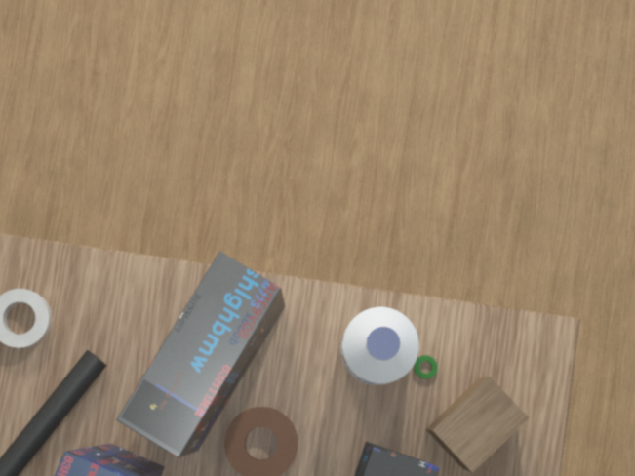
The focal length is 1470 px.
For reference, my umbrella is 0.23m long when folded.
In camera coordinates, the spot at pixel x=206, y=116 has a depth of 2.2m.
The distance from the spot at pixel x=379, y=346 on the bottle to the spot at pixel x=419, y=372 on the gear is 0.15m.
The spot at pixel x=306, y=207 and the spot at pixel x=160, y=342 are 0.76m apart.
